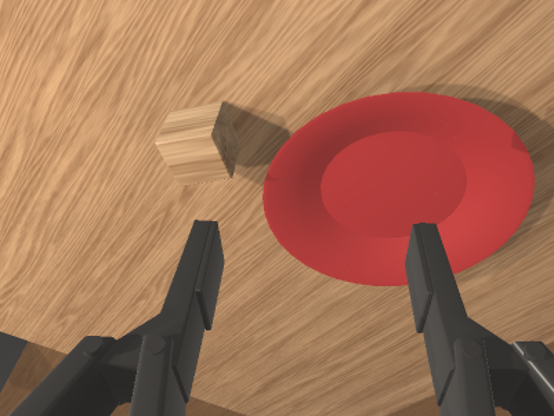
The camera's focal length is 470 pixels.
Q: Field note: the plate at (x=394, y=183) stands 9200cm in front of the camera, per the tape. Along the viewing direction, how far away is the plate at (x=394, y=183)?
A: 9200cm can't be right. It looks like about 31.1cm.
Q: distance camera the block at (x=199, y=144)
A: 26.4cm.
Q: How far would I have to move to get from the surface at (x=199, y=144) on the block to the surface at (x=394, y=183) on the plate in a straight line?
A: 13.3cm.
